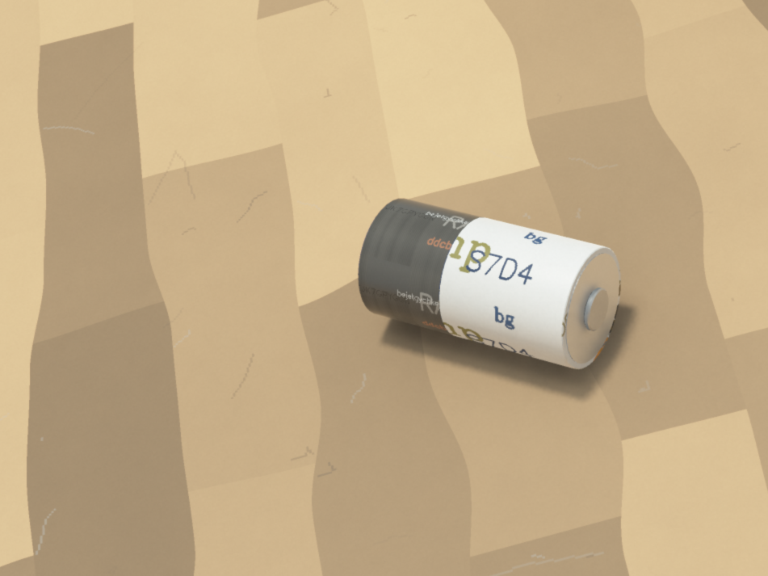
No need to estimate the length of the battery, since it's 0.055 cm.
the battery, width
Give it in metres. 0.025 m
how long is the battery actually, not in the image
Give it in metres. That 0.055 cm doesn't fit this picture. I'd estimate 0.055 m.
